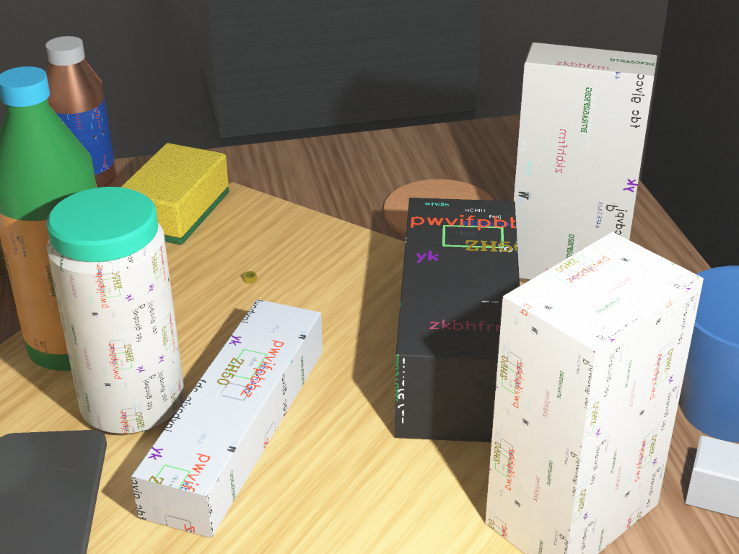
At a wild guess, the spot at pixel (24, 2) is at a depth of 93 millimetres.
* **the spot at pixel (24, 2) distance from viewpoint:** 3027 millimetres
